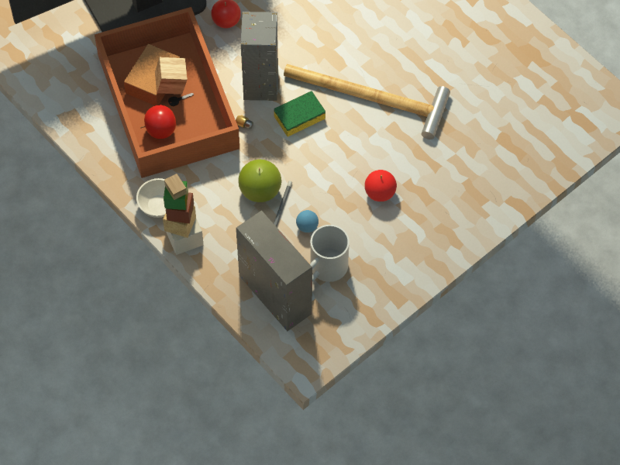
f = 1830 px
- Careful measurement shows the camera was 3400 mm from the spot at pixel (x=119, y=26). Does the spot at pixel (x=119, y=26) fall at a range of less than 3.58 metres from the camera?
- Yes.
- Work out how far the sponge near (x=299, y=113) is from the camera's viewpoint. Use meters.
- Approximately 3.29 metres.
